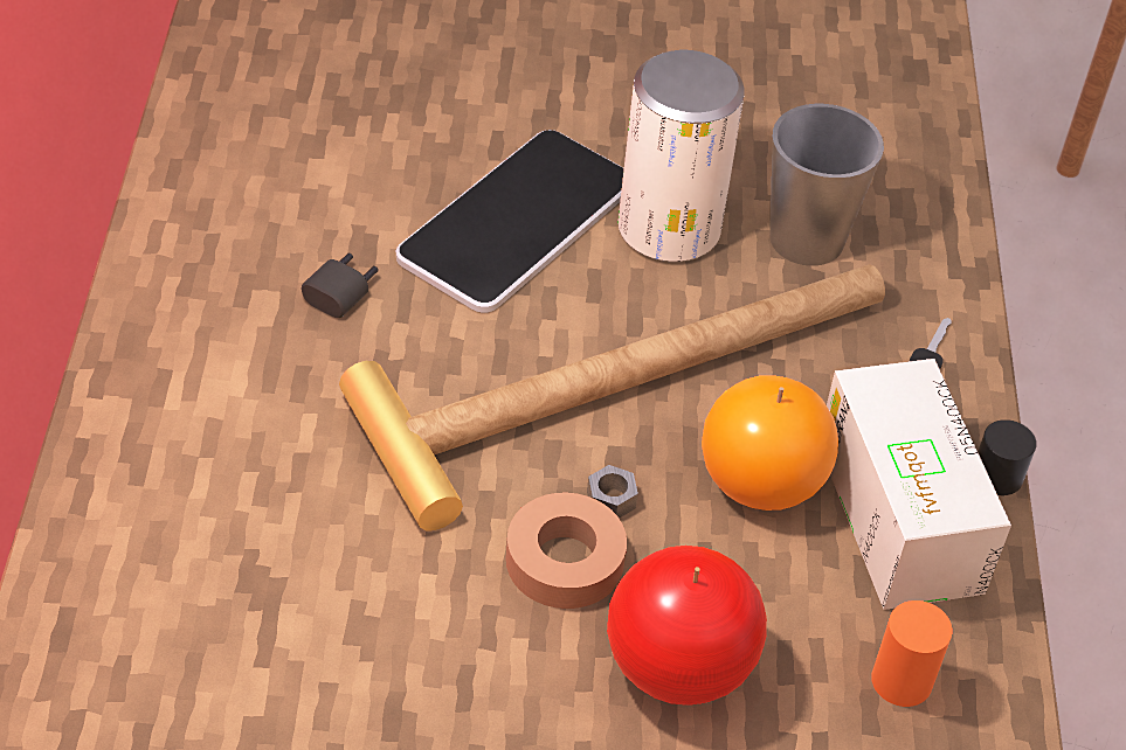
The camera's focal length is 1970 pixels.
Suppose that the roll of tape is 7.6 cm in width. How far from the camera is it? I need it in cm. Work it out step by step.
Actual size ~ 7.6 cm (as stated)
Endpoints: (506, 550), (626, 550)
Apparent size = 626 - 506 = 120 px
Distance from the camera = focal length * actual size / apparent size = 1970 * 7.6 / 120 = 124.8 cm
